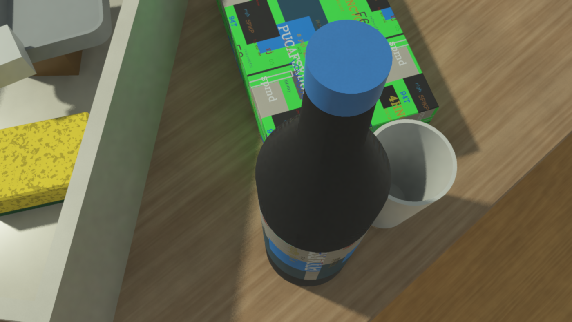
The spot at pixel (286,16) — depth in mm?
473 mm.
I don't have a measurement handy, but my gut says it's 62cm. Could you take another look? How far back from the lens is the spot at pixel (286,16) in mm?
473 mm.
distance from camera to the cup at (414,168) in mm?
428 mm.
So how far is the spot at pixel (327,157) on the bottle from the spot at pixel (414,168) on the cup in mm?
229 mm.
